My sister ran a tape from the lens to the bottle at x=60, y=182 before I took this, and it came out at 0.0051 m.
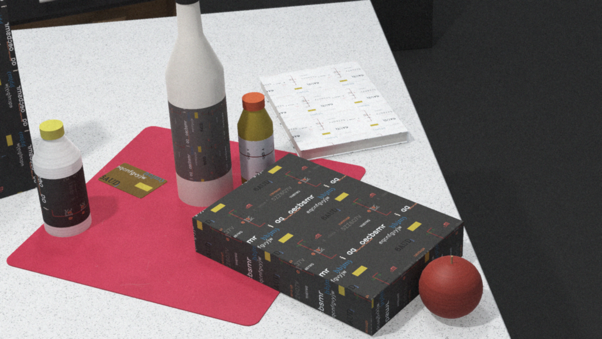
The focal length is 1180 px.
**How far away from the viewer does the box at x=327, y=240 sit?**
1.42 m

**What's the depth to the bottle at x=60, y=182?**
Roughly 1.5 m. The 0.0051 m figure must have the wrong number or unit.

